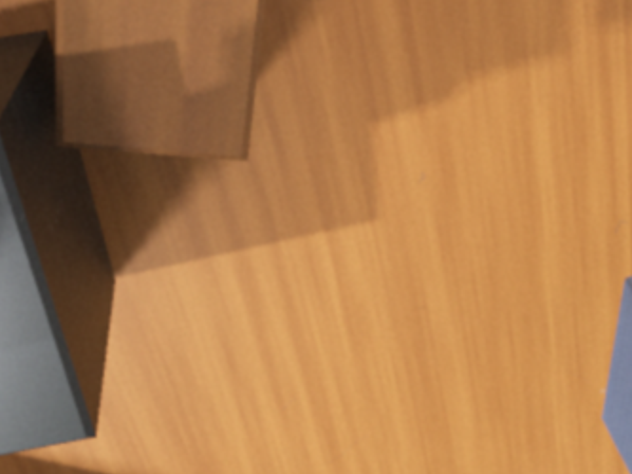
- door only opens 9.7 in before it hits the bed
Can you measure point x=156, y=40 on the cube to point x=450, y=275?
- 3.8 in.
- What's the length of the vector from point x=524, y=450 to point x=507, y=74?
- 4.2 in.
